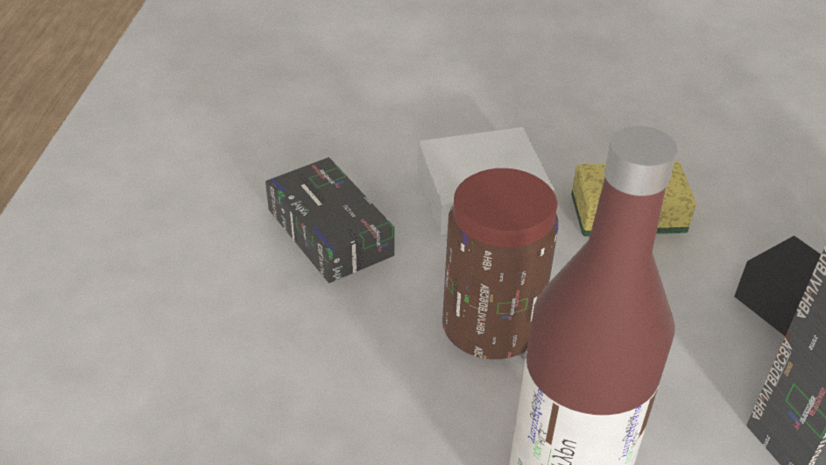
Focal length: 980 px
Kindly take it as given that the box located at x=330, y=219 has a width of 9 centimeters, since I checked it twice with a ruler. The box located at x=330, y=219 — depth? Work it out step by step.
True size = 9.0 cm (as stated)
Opposite edges: (298, 244), (361, 192)
Size in pixels = √((361 - 298)² + (244 - 192)²) = 82 px
Depth = focal length × true size / size in pixels = 980 × 9.0 / 82 = 107.6 cm
